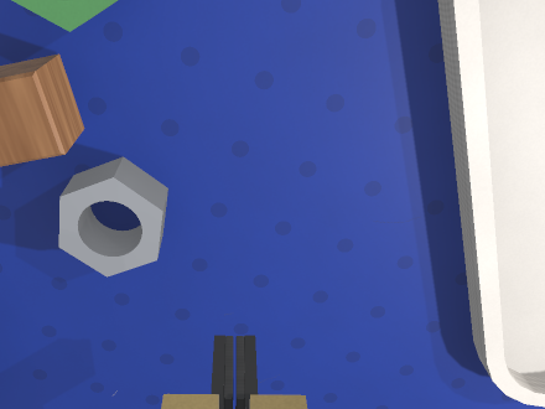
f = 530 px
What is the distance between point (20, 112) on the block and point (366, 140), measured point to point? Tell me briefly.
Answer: Close to 10.6 centimetres.
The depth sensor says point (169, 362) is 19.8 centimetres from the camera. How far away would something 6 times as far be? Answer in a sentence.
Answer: That comes to 118.8 centimetres.
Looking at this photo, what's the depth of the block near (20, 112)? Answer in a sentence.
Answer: It's 12.9 centimetres away.
